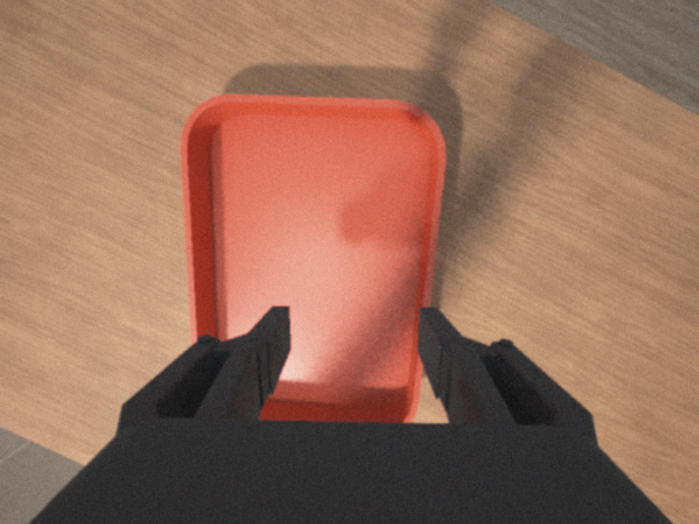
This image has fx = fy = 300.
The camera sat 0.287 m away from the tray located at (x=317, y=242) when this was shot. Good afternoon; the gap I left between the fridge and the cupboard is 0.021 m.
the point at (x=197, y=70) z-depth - 0.266 m.
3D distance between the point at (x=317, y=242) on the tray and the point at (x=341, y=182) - 0.061 m.
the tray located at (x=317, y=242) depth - 0.287 m.
